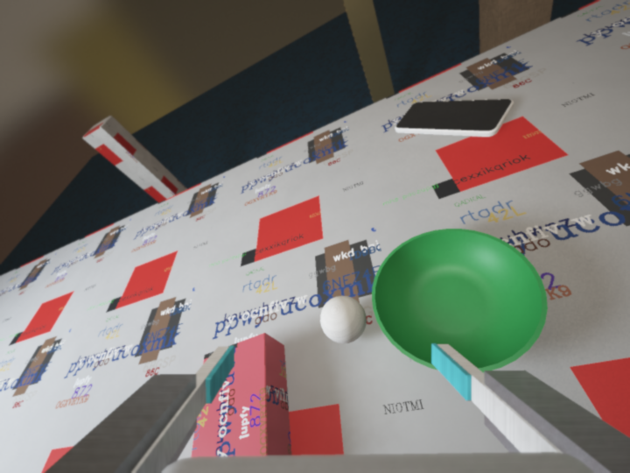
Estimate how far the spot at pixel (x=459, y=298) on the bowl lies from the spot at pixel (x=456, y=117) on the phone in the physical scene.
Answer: The distance is about 26.6 centimetres.
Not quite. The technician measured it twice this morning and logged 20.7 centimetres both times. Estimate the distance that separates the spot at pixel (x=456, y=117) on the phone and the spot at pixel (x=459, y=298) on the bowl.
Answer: I'll go with the given 20.7 centimetres.
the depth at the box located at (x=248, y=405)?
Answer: That's 18.2 centimetres.
